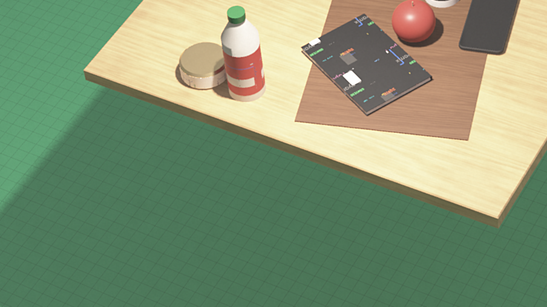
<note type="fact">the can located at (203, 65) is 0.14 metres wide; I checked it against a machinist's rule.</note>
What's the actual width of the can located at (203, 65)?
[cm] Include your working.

Actual span ≈ 14.0 cm, as given
Answer: 14.0 cm
